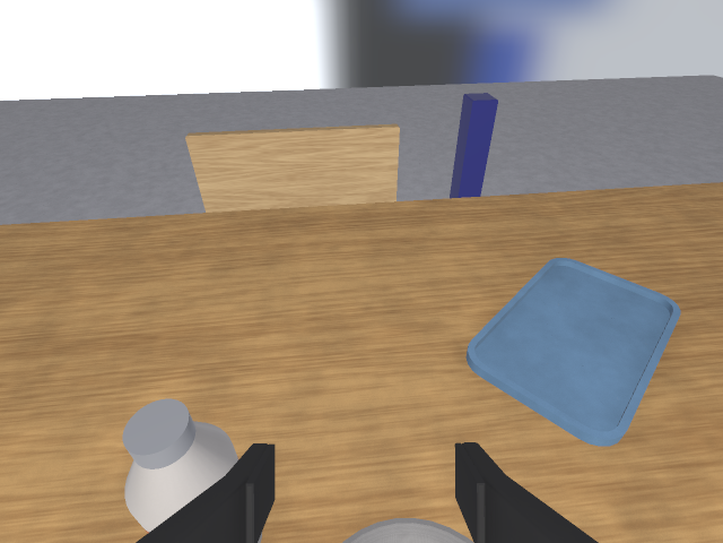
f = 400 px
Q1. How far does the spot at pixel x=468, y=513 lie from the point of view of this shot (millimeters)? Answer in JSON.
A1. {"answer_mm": 122}

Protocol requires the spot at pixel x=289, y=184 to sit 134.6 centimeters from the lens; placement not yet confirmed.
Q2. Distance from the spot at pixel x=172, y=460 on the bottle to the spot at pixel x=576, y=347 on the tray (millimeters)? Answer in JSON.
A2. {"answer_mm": 383}

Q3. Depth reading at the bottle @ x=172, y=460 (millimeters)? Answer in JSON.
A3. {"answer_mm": 191}

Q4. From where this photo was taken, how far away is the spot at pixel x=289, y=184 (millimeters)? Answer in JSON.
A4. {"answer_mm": 1478}

